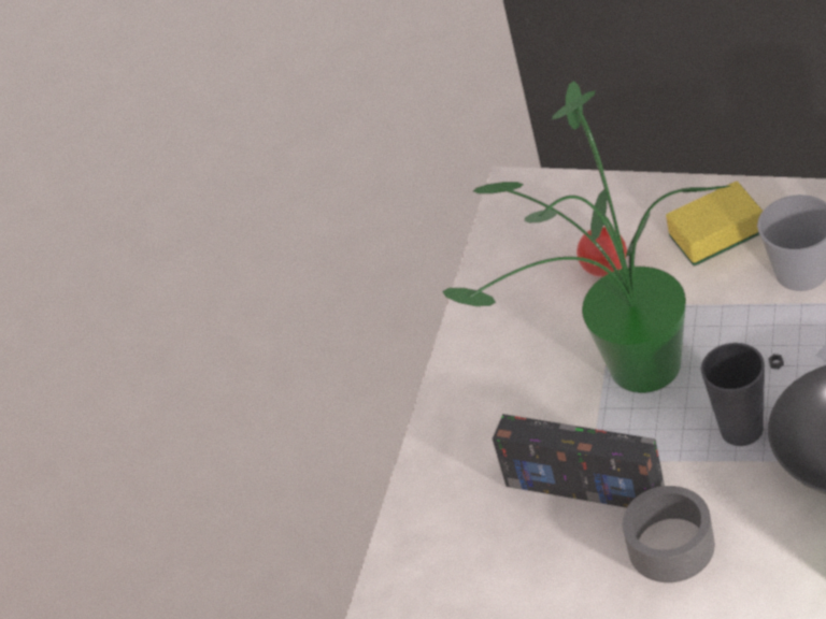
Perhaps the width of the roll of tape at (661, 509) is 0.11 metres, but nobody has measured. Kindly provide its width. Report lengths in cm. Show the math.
Distance: about 226.7 cm
Edge pixels: (626, 541), (711, 527)
Span in the image = sqrt((711 - 626)^2 + (541 - 527)^2) = 86 px
Focal length: about 2120 px
True span = distance * span in the image / focal length = 226.7 * 86 / 2120 = 9.2 cm
